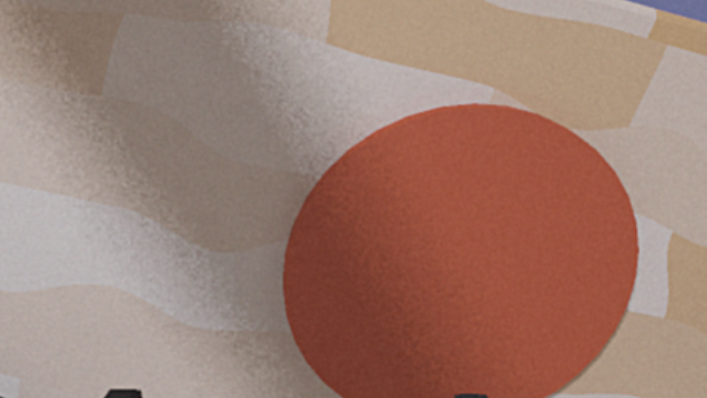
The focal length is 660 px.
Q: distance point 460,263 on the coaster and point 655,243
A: approx 5.3 cm
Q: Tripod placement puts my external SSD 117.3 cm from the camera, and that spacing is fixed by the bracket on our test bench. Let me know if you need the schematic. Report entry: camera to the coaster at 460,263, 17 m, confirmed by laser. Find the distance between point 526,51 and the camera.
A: Its depth is about 15.6 cm.
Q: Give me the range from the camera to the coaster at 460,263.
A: I think there's been a mix-up: it looks like 17.1 cm, not 17 m.
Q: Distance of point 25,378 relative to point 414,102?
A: It's about 12.6 cm.
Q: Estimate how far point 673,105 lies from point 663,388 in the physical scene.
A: My estimate is 8.5 cm.
